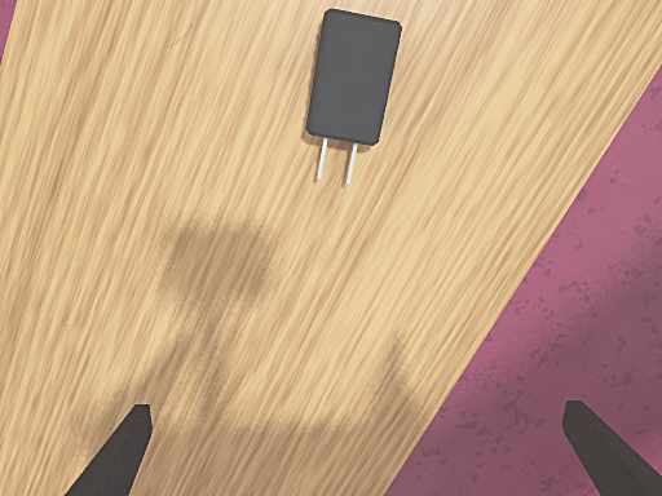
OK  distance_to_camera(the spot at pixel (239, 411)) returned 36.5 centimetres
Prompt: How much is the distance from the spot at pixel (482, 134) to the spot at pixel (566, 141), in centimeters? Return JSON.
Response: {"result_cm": 5}

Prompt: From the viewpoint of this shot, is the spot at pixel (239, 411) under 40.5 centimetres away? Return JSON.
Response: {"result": true}

